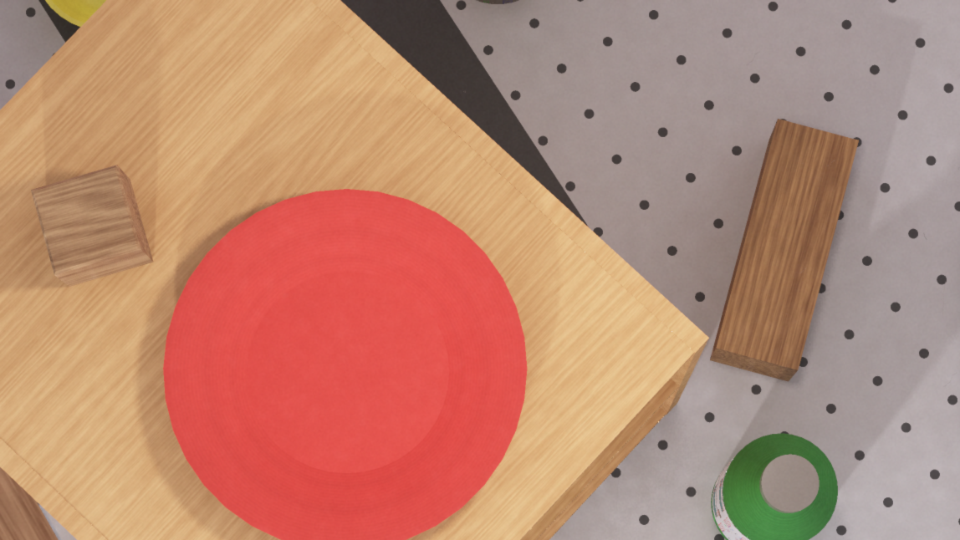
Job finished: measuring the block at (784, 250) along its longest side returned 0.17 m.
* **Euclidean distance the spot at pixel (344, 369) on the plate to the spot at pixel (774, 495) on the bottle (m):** 0.31
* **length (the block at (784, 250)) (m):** 0.17
